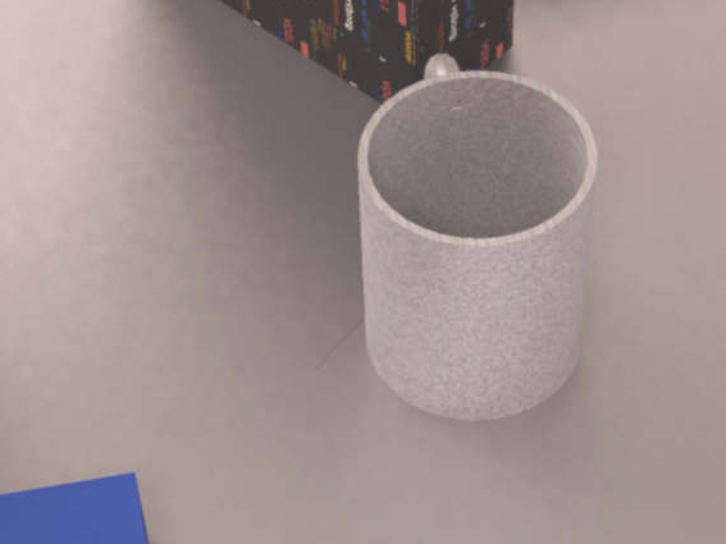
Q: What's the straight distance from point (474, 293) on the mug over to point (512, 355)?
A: 3.7 cm
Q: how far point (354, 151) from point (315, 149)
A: 1.5 cm
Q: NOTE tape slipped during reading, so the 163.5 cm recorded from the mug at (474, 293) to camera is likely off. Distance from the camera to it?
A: 67.5 cm
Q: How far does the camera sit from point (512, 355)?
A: 70.3 cm
